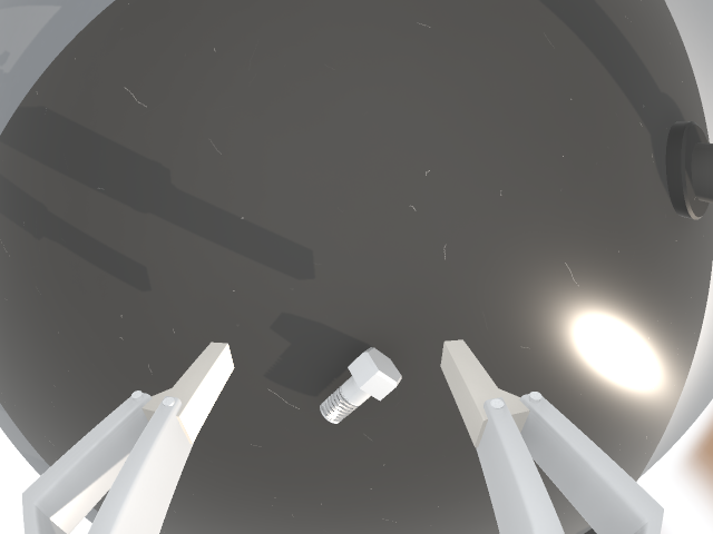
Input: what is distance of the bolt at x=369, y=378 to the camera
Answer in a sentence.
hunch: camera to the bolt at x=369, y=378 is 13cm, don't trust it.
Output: Its depth is about 13.9cm.
